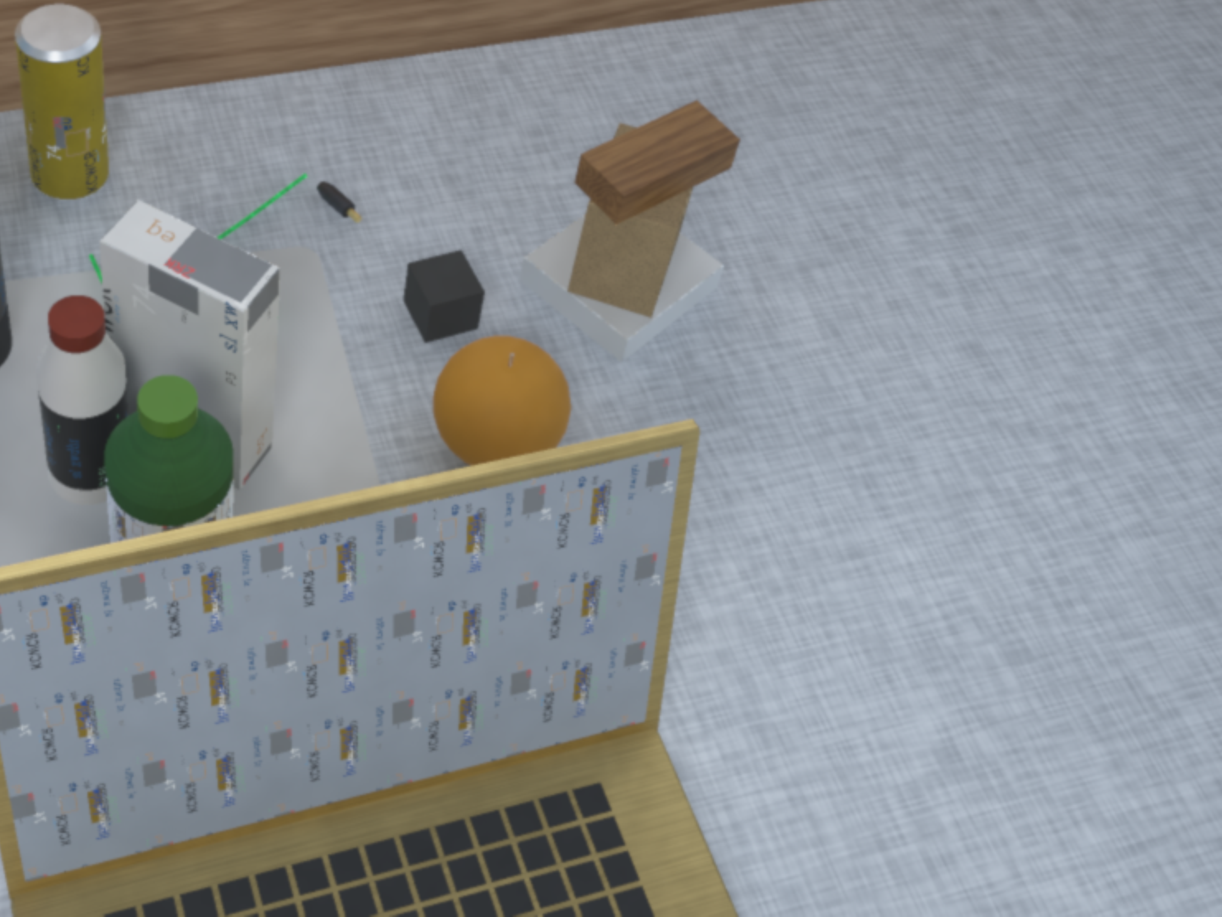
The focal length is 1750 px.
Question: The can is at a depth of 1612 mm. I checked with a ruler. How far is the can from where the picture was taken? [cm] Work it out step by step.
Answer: Depth ≈ 161.2 cm (your figure)
No estimate is needed, so the answer is 161.2 cm.
